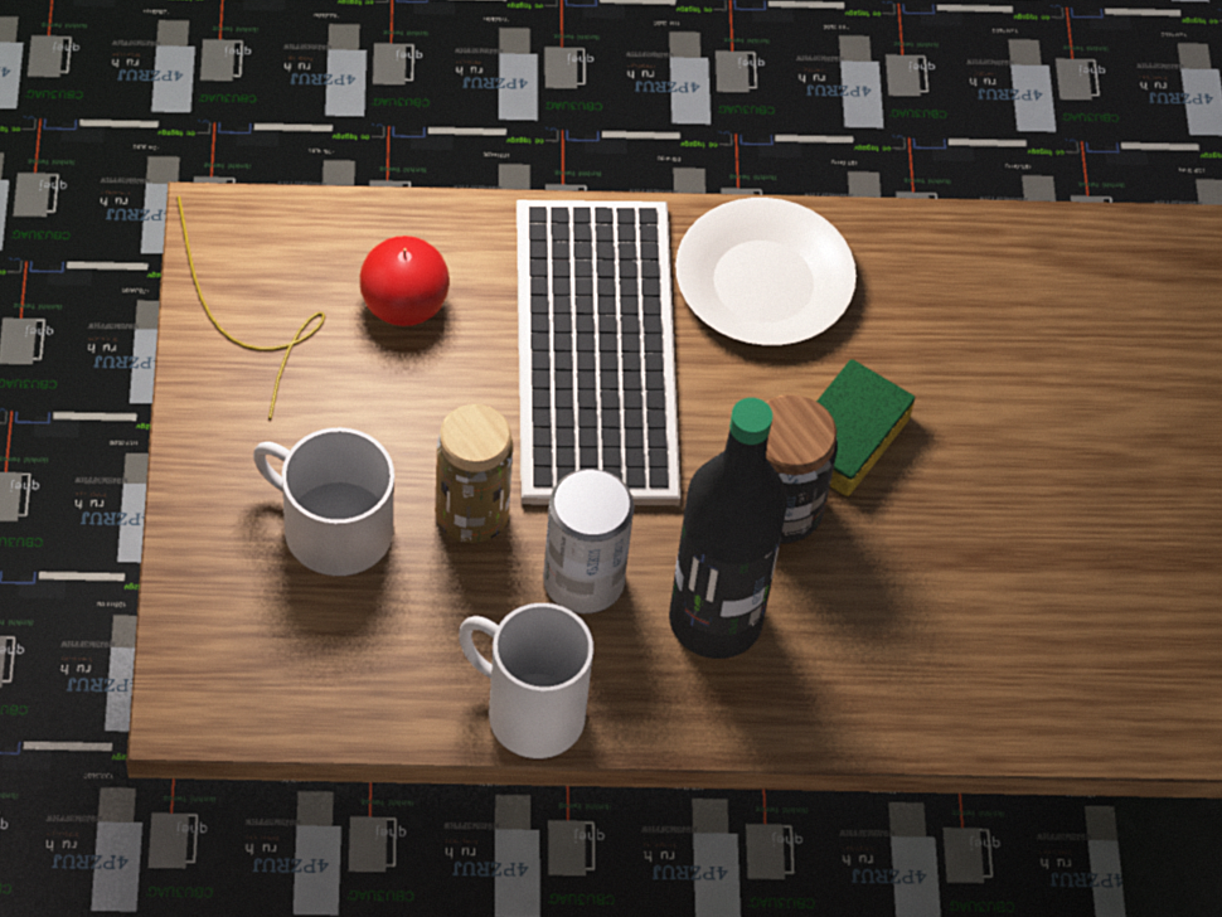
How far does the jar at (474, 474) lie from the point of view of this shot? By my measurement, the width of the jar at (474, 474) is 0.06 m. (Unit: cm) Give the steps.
Real size = 6.0 cm (your figure)
Edges: (436, 471), (510, 476)
Size in pixels = √((510 - 436)² + (476 - 471)²) = 74 px
Focal length ≈ 3300 px
Distance from the camera = focal length × real size / size in pixels = 3300 × 6.0 / 74 = 267.6 cm
